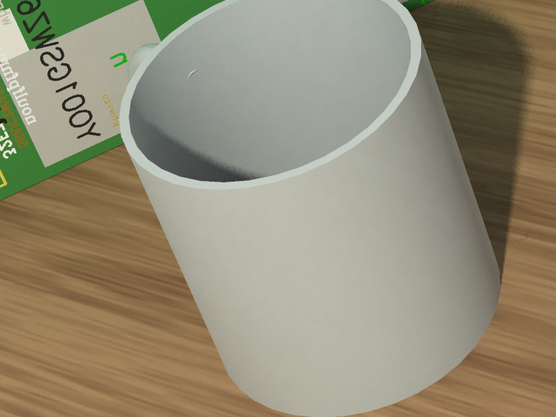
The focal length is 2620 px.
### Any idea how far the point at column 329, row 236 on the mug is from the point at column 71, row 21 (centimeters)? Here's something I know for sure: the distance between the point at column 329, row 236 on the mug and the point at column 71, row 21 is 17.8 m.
About 17.8 centimeters, going by the photo. Is 17.8 m a typo?

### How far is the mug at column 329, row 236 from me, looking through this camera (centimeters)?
73.9 centimeters.

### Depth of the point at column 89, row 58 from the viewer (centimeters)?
88.9 centimeters.

